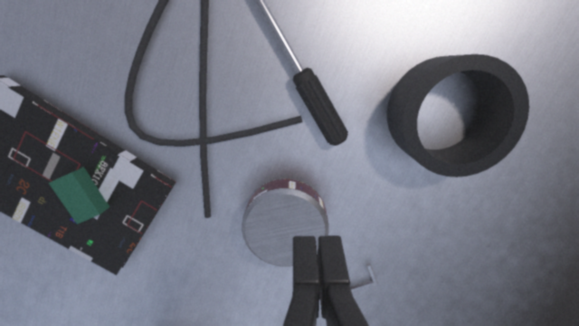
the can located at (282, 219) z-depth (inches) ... 12
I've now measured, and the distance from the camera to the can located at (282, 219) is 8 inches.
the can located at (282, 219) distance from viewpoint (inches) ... 8
